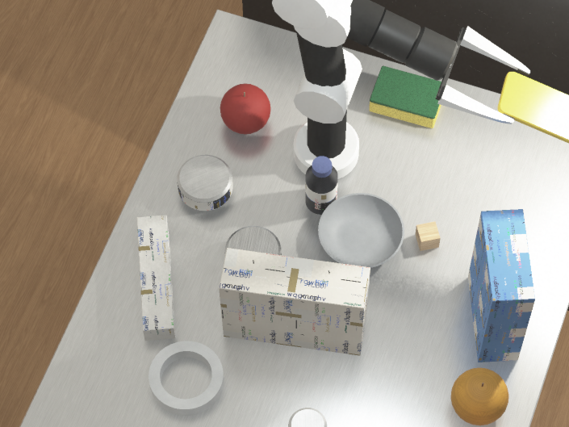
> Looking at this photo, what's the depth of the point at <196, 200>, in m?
2.51 m
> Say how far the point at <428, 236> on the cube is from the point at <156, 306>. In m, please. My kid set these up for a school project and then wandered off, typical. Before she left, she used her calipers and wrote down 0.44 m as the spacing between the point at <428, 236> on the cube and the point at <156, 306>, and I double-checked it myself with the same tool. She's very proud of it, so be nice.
0.44 m
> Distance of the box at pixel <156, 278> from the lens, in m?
2.54 m
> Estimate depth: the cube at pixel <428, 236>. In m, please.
2.58 m
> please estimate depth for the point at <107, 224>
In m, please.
3.71 m
